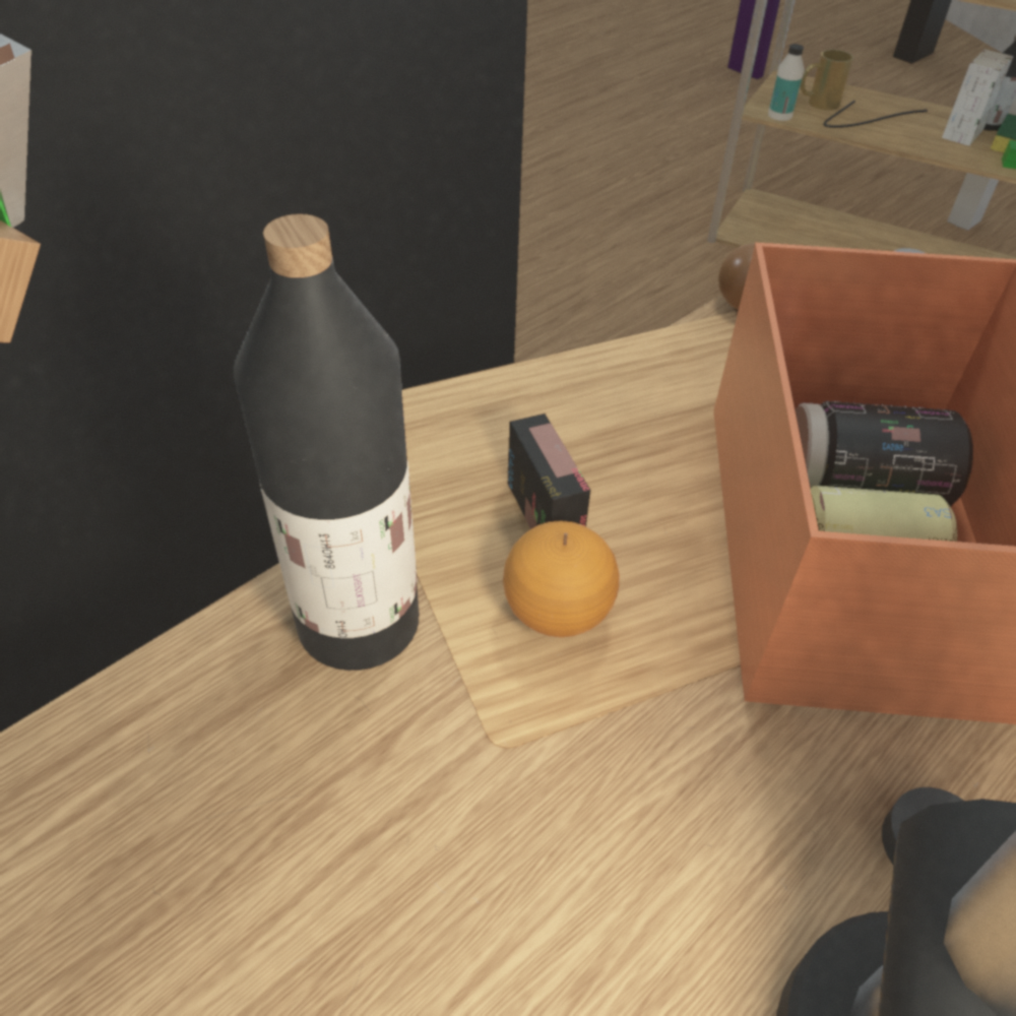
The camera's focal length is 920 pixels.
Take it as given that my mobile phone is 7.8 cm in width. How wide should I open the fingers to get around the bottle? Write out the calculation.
Distance ~ 50.7 cm
Edge pixels: (254, 460), (404, 423)
Size in pixels = sqrt((404 - 254)**2 + (460 - 423)**2) = 154 px
Physical size = distance * size in pixels / focal length = 50.7 * 154 / 920 = 8.5 cm
